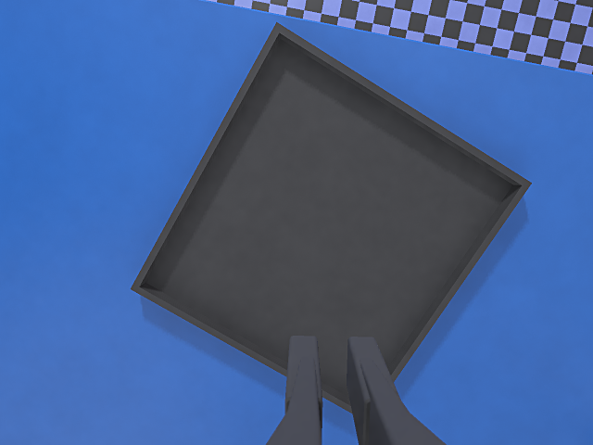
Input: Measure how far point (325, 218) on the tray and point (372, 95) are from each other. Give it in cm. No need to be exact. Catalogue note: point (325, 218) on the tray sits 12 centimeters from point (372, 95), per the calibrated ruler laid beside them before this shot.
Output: From what you told me, 12 centimeters.
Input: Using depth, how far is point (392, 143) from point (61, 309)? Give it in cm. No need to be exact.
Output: Straight line: 37 centimeters.
